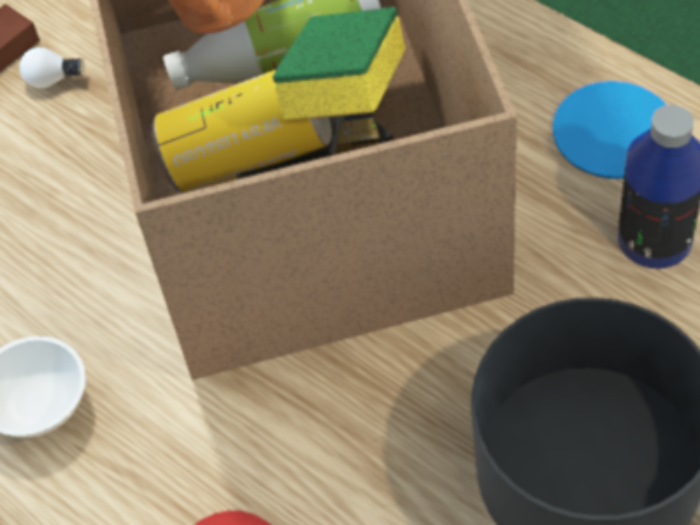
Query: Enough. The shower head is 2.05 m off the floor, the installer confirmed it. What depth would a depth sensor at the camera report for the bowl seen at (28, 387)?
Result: about 1.147 m
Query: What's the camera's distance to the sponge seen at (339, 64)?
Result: about 1.007 m
